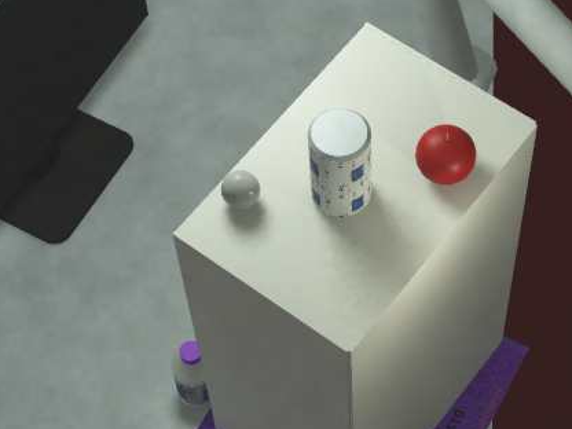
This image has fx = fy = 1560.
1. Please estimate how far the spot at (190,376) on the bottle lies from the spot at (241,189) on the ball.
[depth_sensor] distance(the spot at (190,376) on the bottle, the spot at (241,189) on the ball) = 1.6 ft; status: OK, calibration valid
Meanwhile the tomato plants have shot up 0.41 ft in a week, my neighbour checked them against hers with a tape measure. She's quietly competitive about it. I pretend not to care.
1.6 ft
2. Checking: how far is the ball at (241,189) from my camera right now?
5.2 ft
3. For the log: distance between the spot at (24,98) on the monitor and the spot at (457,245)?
2.4 ft
